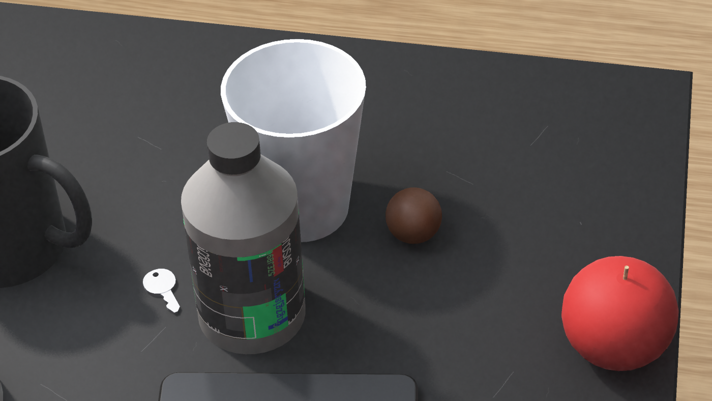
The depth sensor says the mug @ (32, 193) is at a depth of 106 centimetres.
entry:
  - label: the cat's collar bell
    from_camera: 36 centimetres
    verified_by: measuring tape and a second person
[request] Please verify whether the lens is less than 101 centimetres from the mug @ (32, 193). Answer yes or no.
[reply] No
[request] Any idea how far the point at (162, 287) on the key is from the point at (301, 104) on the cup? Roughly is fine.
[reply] 16 centimetres
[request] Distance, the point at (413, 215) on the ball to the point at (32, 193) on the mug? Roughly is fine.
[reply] 26 centimetres
